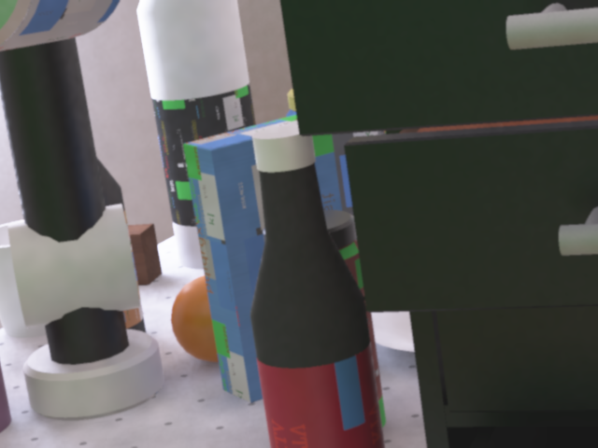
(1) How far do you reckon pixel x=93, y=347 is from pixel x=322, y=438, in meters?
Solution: 0.338
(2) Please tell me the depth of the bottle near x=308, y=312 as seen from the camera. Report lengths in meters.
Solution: 0.813
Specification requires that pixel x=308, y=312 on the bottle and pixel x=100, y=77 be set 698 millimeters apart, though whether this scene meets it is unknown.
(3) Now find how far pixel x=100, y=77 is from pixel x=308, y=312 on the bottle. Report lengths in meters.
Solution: 1.303
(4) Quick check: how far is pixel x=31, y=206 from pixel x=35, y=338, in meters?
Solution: 0.238
